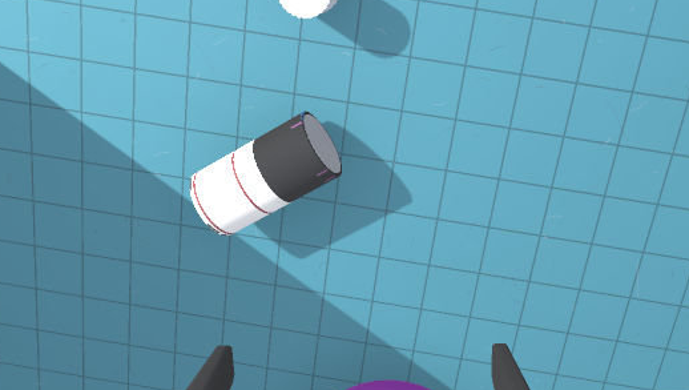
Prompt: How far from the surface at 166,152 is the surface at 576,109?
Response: 19.5 cm

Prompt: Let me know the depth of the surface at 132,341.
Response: 36 cm

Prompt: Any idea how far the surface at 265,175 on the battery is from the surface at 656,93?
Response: 17.7 cm

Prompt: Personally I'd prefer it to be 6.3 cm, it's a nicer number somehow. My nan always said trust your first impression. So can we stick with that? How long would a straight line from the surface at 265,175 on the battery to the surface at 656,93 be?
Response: 17.7 cm

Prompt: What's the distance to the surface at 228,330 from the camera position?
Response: 35 cm

